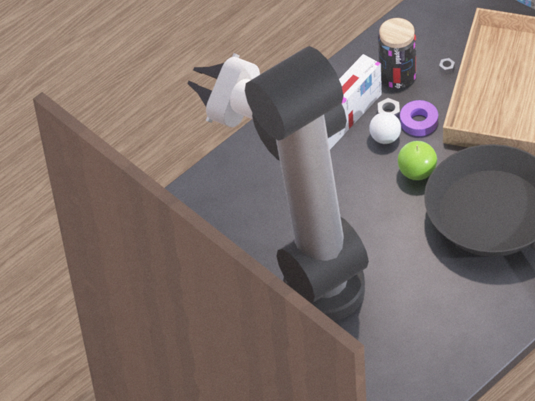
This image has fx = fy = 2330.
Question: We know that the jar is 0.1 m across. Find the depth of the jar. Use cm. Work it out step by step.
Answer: True size: about 10.0 cm (given)
Edges: (378, 52), (415, 52)
Size in pixels = 415 - 378 = 37 px
Depth = focal length * true size / size in pixels = 2330 * 10.0 / 37 = 629.7 cm
